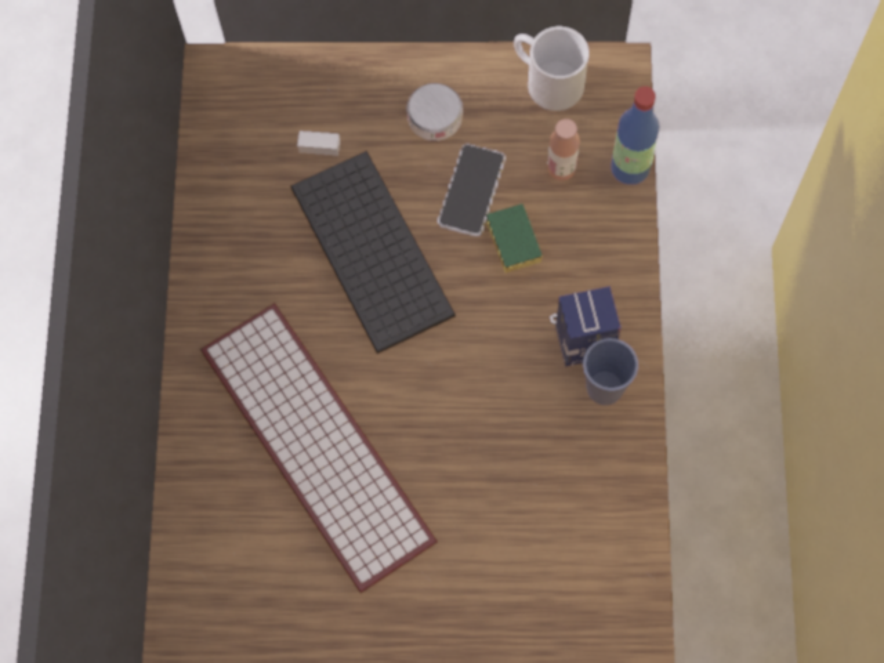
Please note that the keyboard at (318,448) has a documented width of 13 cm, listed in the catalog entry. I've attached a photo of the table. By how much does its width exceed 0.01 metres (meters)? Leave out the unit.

0.12

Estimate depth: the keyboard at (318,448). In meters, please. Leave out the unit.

2.42

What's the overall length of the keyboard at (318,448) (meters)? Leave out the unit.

0.44

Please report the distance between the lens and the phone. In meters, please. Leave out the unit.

2.56

